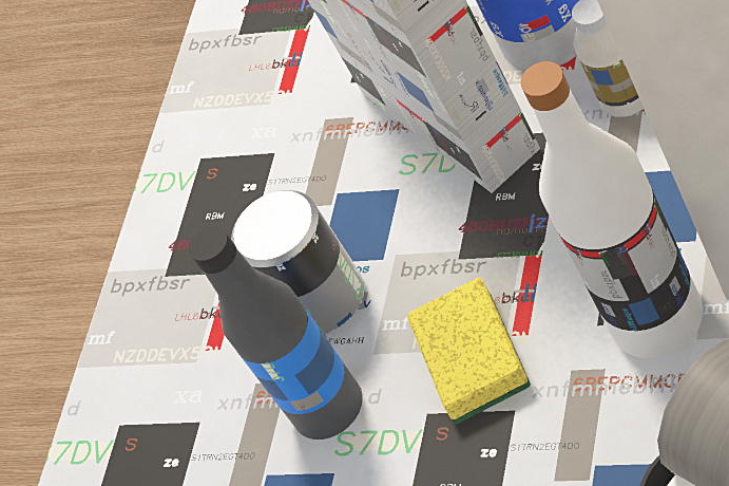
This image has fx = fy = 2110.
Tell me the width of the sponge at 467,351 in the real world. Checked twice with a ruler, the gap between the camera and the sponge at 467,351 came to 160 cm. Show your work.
Distance from the camera: about 160.0 cm (your figure)
Opposite edges: (428, 368), (507, 332)
Apparent span = sqrt((507 - 428)^2 + (368 - 332)^2) = 87 px
Physical span = distance from the camera * apparent span / focal length = 160.0 * 87 / 2110 = 6.6 cm
